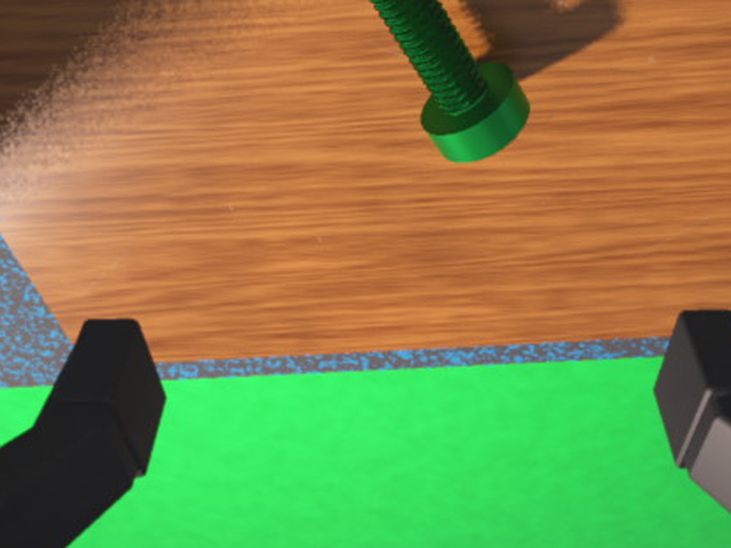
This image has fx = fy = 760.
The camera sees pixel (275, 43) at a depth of 8.8 in.
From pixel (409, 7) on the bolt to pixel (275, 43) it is 2 in.
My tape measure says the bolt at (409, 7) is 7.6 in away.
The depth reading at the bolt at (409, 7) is 7.6 in.
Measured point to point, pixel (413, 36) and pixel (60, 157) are 5.4 in apart.
